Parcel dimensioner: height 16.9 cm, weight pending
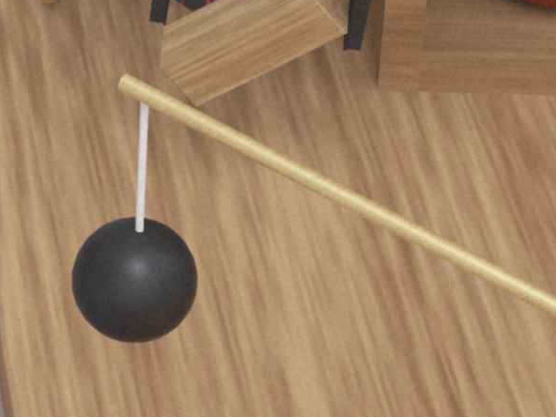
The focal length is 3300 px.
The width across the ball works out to 3.9 cm.
